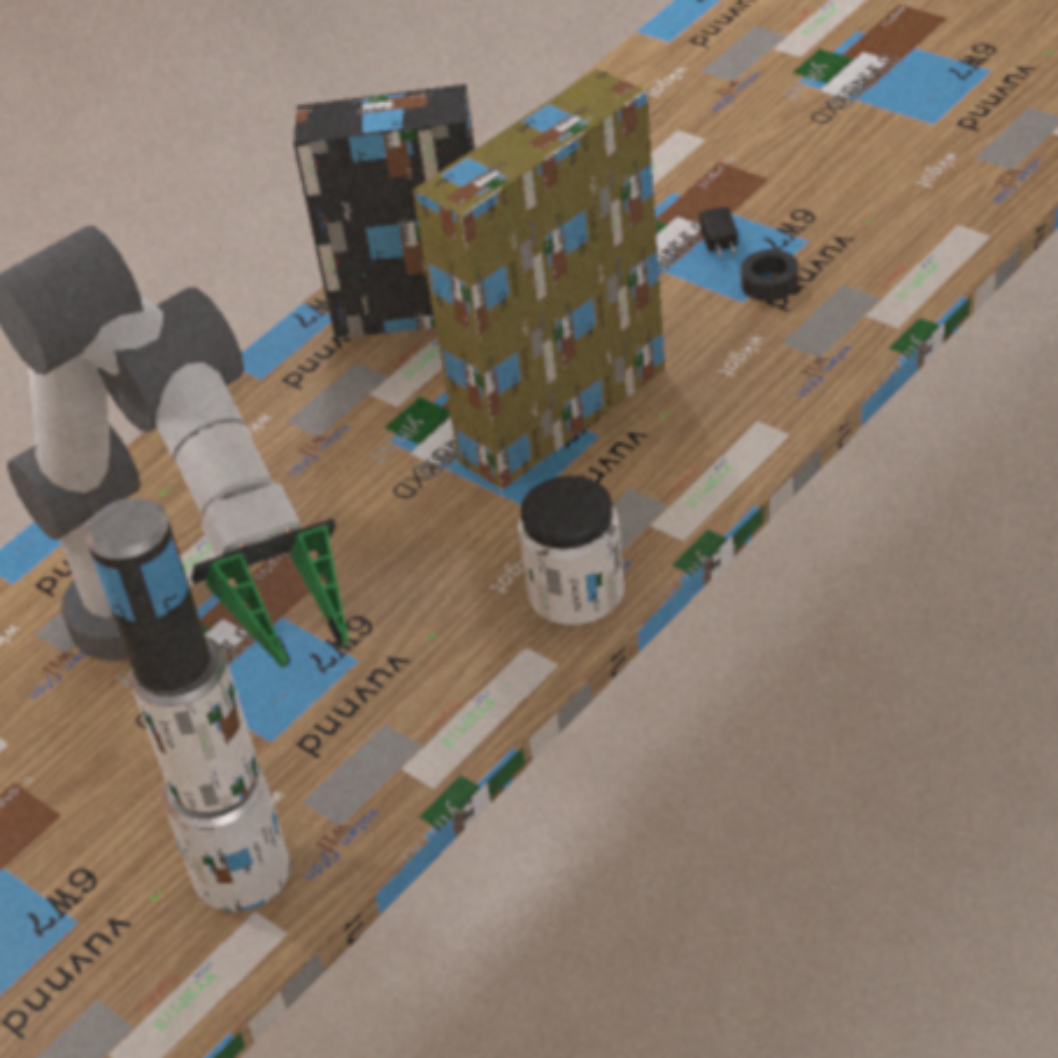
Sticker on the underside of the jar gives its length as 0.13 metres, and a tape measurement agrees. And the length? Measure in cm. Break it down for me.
True span ~ 13.0 cm (as stated)
There's nothing to calculate: the length is 13.0 cm.
